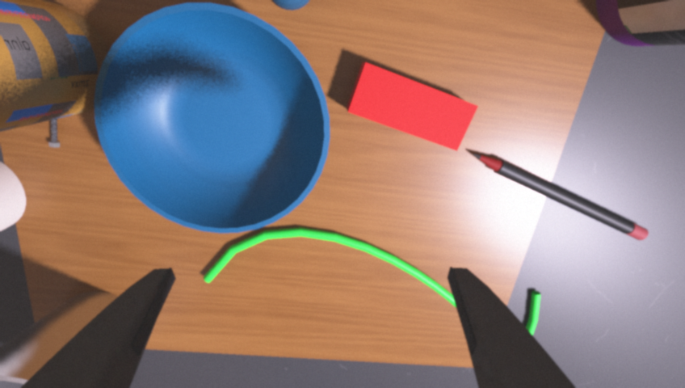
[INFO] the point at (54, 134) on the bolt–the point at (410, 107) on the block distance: 20.1 centimetres
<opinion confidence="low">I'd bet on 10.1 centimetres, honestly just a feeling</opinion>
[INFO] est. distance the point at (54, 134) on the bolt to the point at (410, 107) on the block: 20.1 centimetres
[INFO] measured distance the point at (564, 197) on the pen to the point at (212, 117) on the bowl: 22.3 centimetres
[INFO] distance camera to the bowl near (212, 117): 20.4 centimetres
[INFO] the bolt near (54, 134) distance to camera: 20.3 centimetres
